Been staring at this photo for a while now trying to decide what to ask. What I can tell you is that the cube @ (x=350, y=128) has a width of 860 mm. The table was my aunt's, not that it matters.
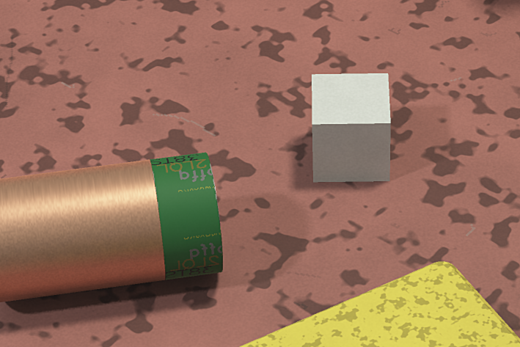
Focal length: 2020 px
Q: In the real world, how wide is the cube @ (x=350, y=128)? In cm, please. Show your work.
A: 860 mm can't be right, so I'll go by the picture.
Distance ≈ 56.9 cm
Opposite edges: (312, 127), (390, 127)
Size in the image = 390 − 312 = 78 px
Real size = distance × size in the image / focal length = 56.9 × 78 / 2020 = 2.2 cm
